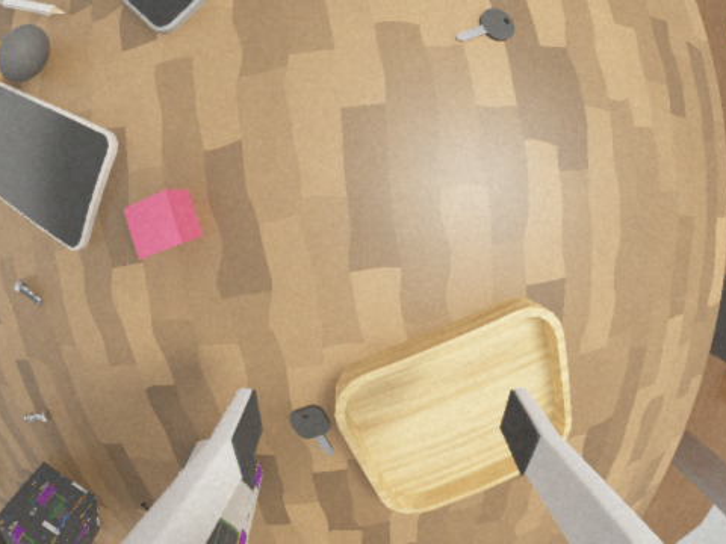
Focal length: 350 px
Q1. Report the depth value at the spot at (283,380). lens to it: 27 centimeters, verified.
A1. 27 centimeters

